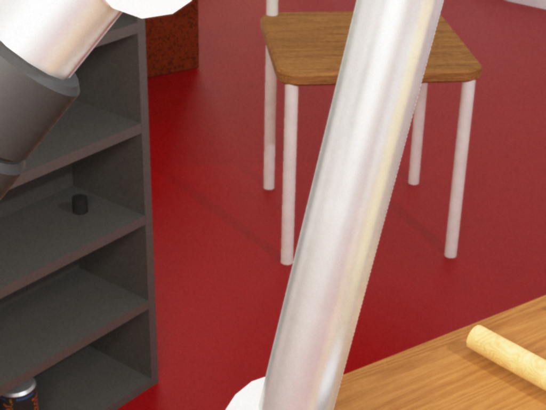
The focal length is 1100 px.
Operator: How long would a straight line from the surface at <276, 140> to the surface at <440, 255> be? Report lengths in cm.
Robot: Straight-line distance, the surface at <276, 140> to the surface at <440, 255>: 73.9 cm.
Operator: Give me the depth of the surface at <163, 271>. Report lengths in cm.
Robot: The camera is separated from the surface at <163, 271> by 244 cm.
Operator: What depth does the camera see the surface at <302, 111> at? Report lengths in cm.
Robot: Along the camera's viewing axis, the surface at <302, 111> is 328.1 cm out.
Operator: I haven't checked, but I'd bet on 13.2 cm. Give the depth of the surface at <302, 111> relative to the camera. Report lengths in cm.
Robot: In camera coordinates, the surface at <302, 111> has a depth of 328.1 cm.
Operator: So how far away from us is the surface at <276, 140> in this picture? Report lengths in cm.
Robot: The camera is separated from the surface at <276, 140> by 308.6 cm.
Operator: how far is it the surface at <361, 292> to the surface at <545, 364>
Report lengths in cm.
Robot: As the crow flies, the surface at <361, 292> to the surface at <545, 364> is 34.4 cm.
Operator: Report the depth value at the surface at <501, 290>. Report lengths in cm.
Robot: Measured from the camera, the surface at <501, 290> is 239.6 cm away.
